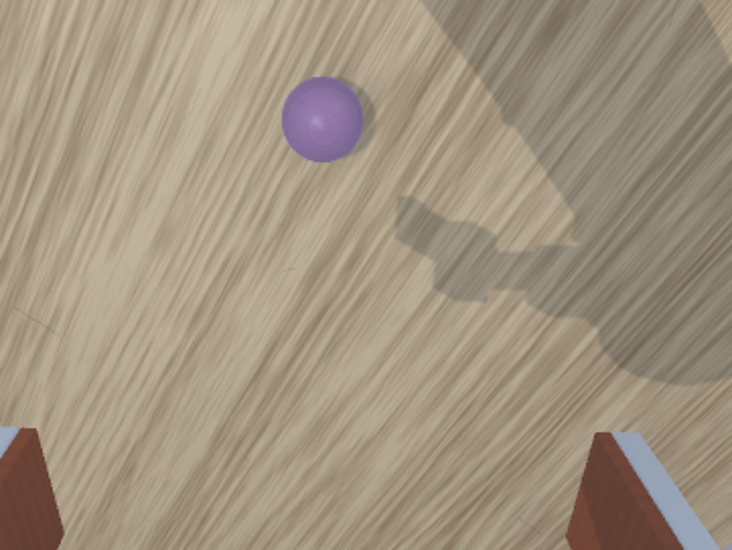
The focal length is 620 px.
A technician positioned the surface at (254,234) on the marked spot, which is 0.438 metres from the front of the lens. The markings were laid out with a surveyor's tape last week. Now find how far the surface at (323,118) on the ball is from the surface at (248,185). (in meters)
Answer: Around 0.089 metres
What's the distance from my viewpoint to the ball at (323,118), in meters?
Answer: Around 0.359 metres
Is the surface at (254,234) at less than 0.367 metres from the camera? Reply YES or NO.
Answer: NO
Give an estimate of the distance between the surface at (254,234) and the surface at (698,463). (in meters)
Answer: Around 0.456 metres
